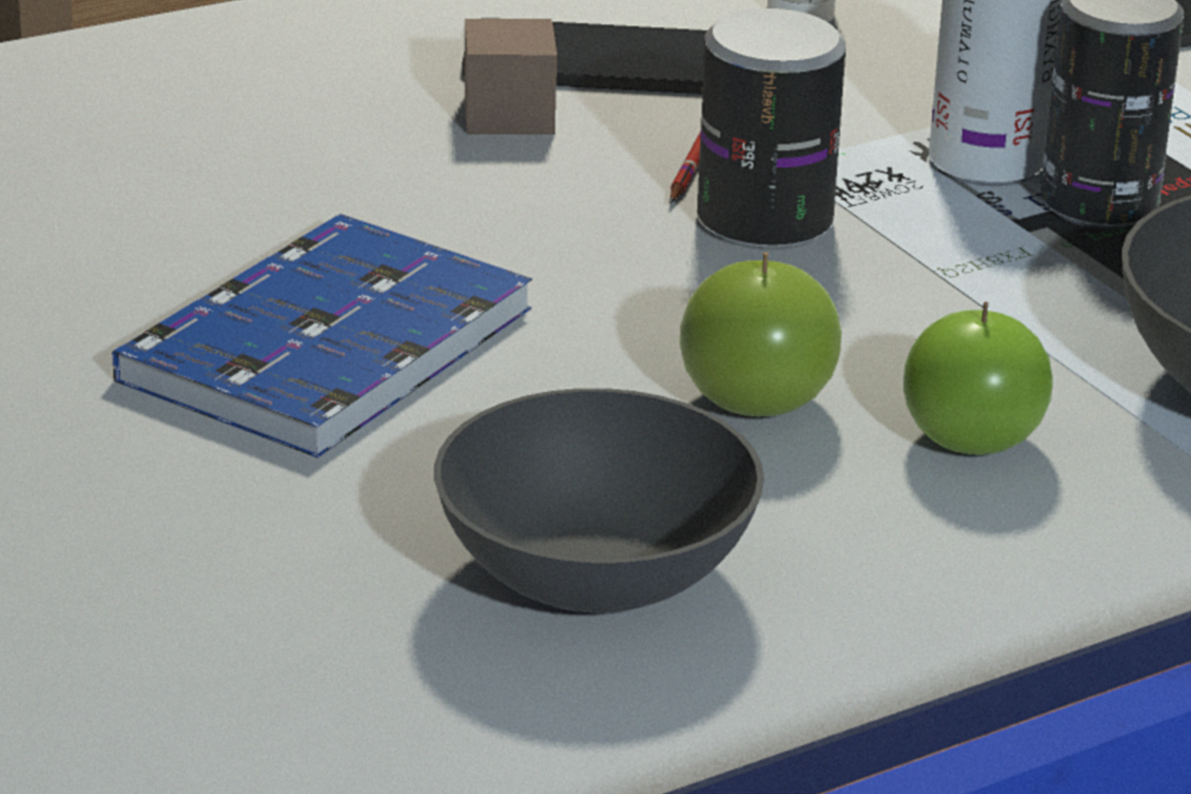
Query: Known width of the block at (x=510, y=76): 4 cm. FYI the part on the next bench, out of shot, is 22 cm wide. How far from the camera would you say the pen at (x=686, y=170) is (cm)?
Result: 136 cm
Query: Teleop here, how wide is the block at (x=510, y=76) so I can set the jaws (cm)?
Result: 4 cm
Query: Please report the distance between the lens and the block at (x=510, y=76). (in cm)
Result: 138 cm
